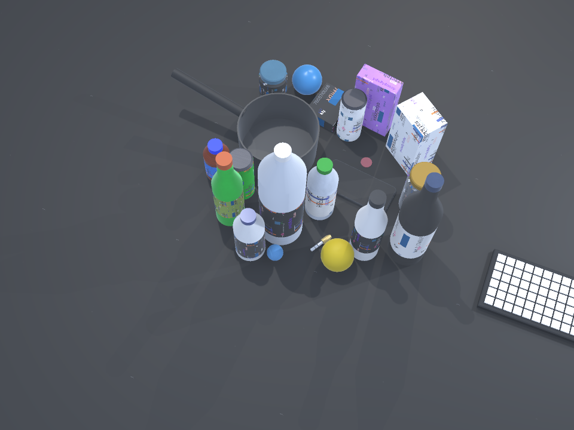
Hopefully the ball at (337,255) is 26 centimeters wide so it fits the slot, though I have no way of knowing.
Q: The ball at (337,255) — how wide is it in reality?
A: 7 centimeters
